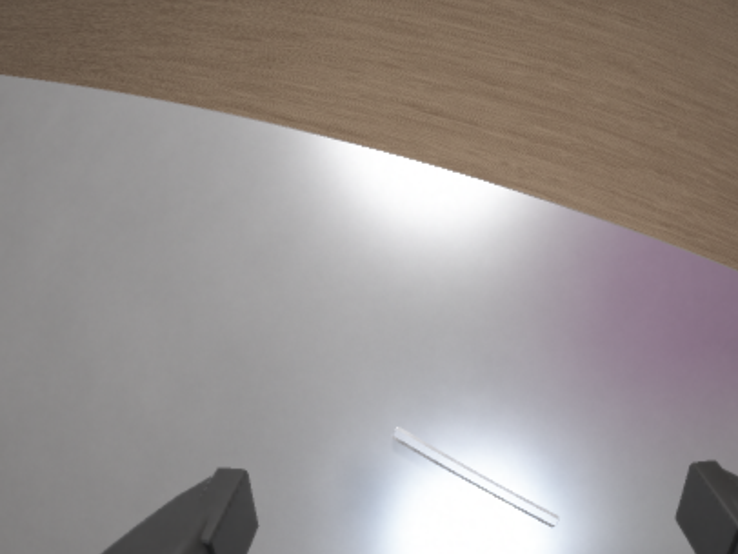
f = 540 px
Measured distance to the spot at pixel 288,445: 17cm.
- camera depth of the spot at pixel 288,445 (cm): 17
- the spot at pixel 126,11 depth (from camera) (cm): 110.6
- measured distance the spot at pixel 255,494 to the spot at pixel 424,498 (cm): 5.6
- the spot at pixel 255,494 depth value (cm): 16.6
